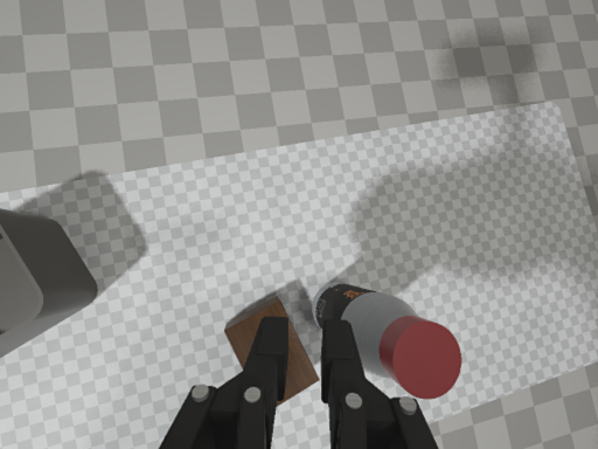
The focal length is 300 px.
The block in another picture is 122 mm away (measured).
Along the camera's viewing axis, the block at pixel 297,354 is 212 mm out.
